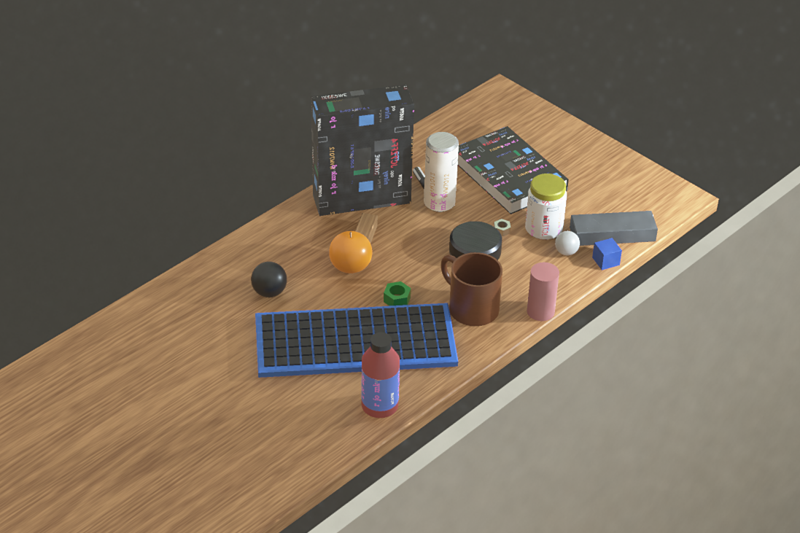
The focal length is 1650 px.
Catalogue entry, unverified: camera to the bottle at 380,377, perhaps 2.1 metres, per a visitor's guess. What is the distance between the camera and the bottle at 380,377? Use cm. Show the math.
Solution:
Actual size ≈ 5.3 cm
Edge pixels: (362, 375), (399, 375)
Apparent size = 399 - 362 = 37 px
Distance = focal length × actual size / apparent size = 1650 × 5.3 / 37 = 236.4 cm
